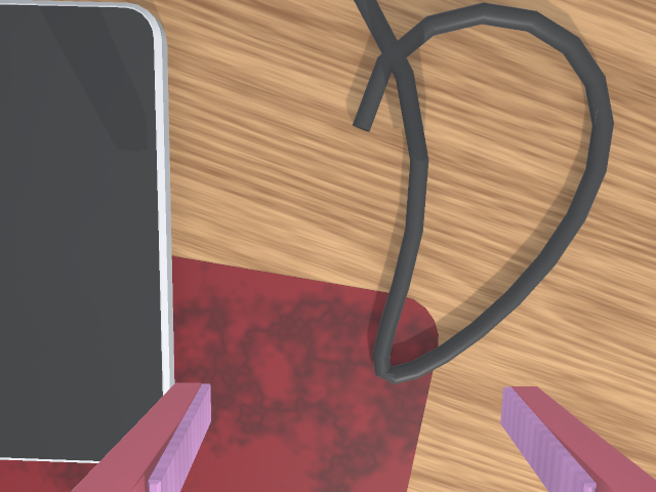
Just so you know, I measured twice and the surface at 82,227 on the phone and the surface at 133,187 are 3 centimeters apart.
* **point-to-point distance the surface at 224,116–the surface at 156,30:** 4 centimeters
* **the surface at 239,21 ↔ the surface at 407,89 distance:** 8 centimeters
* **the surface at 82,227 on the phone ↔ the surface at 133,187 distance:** 3 centimeters
